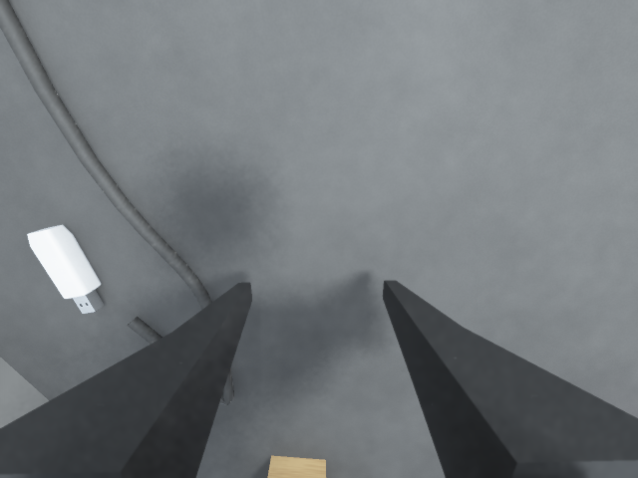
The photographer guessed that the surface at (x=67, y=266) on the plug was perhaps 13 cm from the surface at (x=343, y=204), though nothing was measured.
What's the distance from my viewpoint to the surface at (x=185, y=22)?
It's 10.4 cm away.

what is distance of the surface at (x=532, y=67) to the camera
About 10.7 cm from the camera.

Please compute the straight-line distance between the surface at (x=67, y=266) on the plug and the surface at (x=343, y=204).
roughly 14.5 cm

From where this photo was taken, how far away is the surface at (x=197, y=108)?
11.5 cm.

